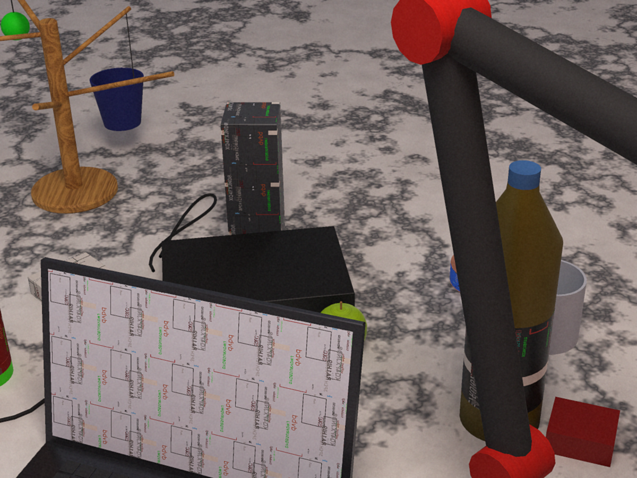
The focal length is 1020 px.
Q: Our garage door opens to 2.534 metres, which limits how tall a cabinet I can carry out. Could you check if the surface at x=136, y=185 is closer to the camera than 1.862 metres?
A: yes
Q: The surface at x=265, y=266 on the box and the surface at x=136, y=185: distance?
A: 0.376 metres
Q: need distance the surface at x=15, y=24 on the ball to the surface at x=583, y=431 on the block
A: 1.019 metres
